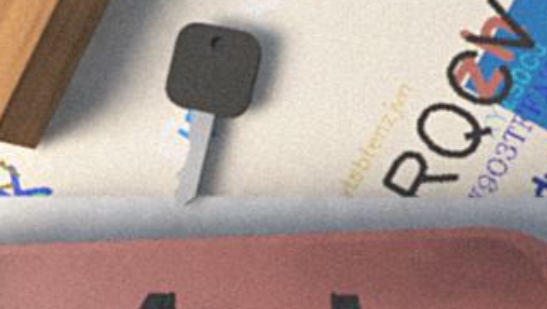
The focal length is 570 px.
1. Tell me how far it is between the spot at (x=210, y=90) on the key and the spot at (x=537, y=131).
8.9 cm
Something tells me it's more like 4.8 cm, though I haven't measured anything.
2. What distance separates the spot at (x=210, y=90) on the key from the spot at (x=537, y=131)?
8.9 cm
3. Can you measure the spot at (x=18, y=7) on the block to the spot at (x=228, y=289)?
9.2 cm
